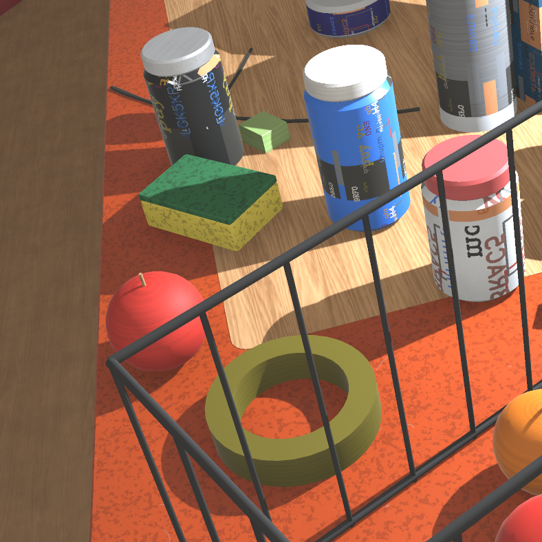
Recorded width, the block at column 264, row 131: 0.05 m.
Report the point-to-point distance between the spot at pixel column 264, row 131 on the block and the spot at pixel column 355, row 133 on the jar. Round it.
approximately 0.24 m
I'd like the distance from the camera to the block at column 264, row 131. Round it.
approximately 1.23 m
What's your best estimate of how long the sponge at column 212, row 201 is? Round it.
approximately 0.14 m
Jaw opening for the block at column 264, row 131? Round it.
0.05 m
